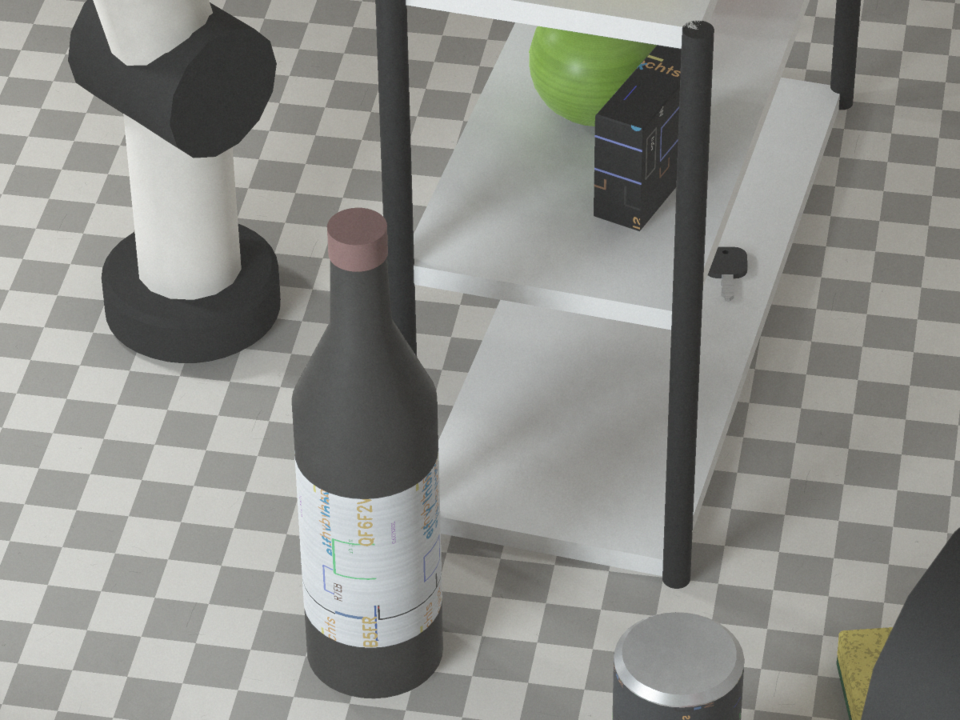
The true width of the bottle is 0.07 metres.
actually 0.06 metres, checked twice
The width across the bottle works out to 0.06 metres.
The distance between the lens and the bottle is 1.41 metres.
